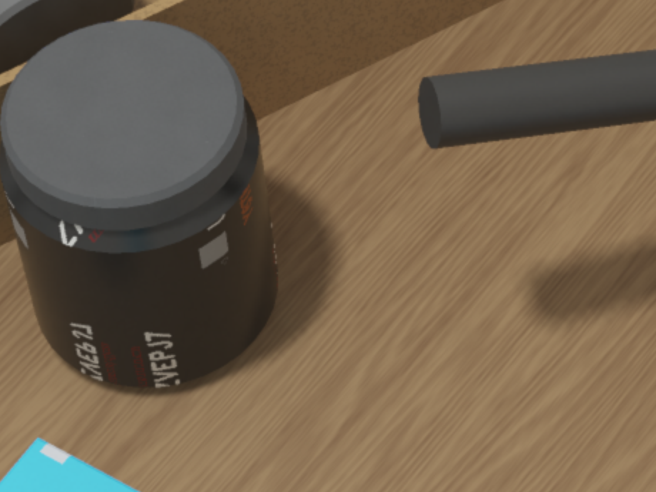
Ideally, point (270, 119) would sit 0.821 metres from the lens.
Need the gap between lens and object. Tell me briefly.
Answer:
Maybe 1.032 metres.
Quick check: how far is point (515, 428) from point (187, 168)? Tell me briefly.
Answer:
That's roughly 0.141 metres.
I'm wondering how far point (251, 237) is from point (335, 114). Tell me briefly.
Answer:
approx 0.11 metres
